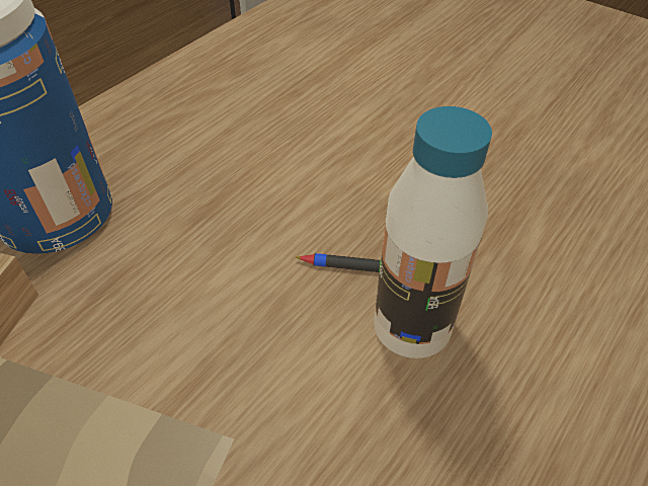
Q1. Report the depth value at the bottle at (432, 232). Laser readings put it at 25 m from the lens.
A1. Roughly 25 cm. The 25 m figure must have the wrong number or unit.

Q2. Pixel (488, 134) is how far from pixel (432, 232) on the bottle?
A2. Around 5 cm.

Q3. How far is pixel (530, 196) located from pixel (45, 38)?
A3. It comes to 32 cm.

